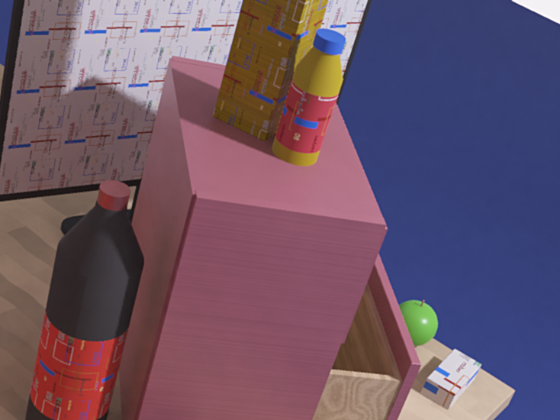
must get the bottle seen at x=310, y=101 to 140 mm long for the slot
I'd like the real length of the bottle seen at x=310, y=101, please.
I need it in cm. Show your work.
Depth ≈ 111.8 cm
Opposite edges: (291, 163), (332, 30)
Size in pixels = √((332 - 291)² + (163 - 30)²) = 139 px
Focal length ≈ 1130 px
Physical size = depth · size in pixels / focal length = 111.8 · 139 / 1130 = 13.8 cm
